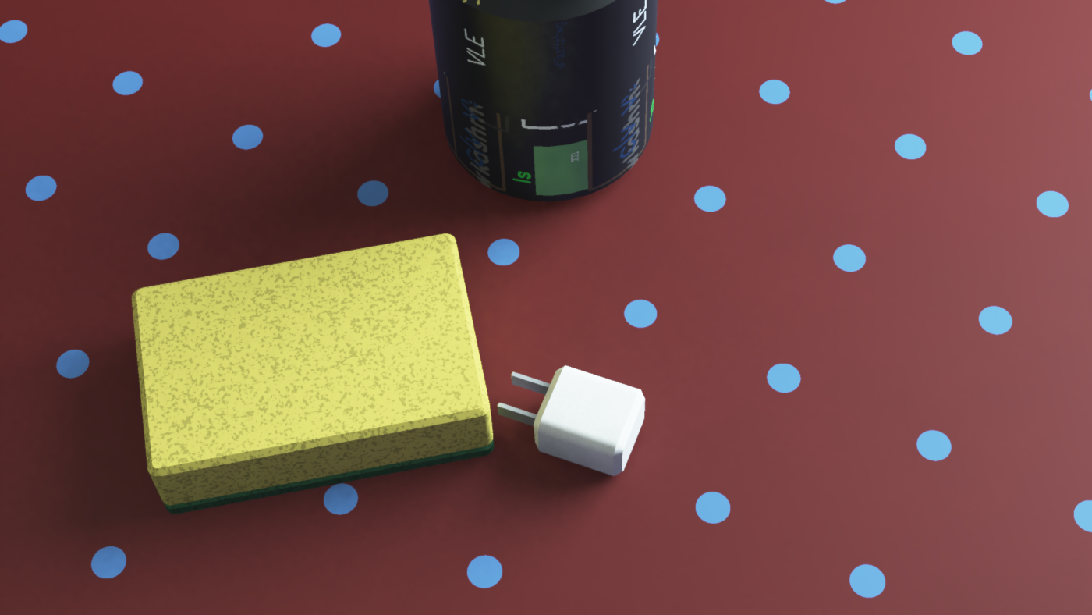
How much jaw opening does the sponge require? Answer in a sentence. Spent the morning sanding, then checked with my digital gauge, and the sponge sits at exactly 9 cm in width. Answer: You said it's 9 cm.
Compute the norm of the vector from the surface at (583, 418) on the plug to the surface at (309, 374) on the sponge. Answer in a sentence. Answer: It comes to 10.6 cm.
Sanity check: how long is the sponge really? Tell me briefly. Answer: 13 cm.
